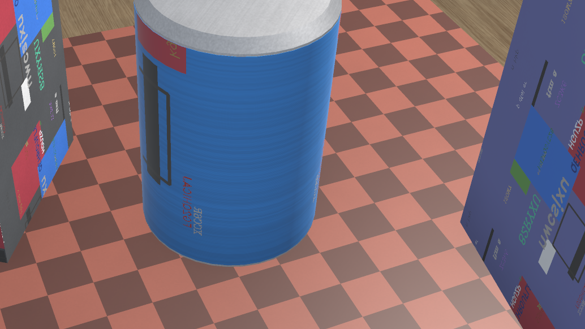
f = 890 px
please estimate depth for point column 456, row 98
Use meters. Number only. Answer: 0.463
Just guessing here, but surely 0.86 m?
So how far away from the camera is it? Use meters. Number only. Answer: 0.463
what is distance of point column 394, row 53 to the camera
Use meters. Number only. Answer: 0.49
